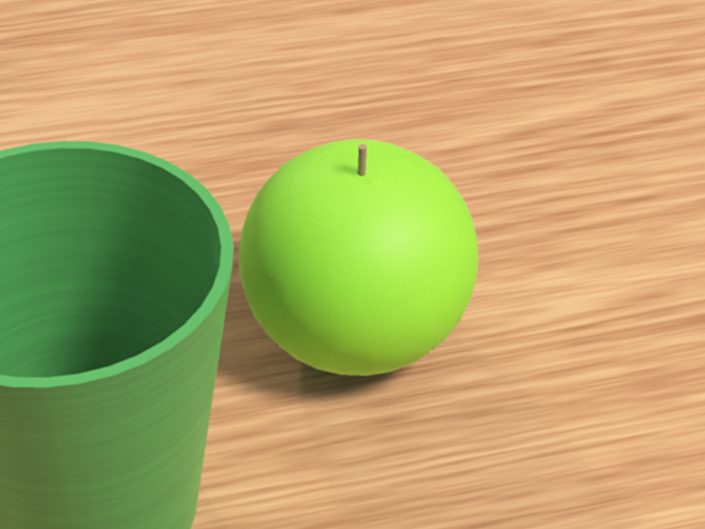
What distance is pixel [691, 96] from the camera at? About 60.6 cm.
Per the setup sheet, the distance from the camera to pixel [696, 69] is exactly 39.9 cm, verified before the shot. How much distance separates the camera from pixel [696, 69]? 39.9 cm.
